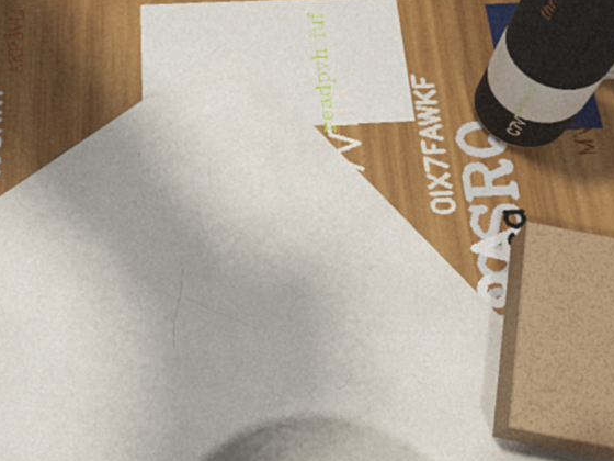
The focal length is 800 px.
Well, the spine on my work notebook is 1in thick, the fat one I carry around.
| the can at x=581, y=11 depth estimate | 14in |
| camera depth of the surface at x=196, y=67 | 18in |
